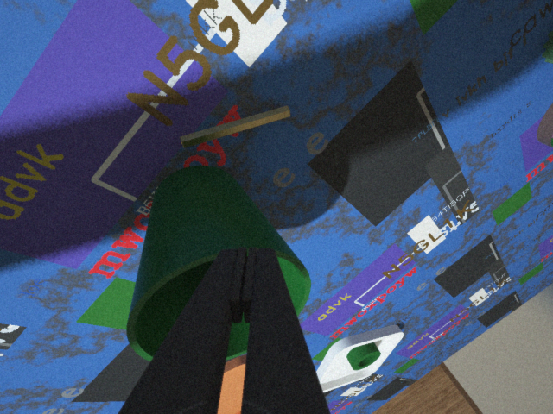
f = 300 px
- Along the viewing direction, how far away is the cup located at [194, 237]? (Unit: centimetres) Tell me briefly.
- Close to 13 cm.
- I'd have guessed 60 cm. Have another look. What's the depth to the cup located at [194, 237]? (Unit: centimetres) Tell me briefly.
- 13 cm, roughly.
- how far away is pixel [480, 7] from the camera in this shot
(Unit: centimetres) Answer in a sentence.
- It's about 19 cm away.
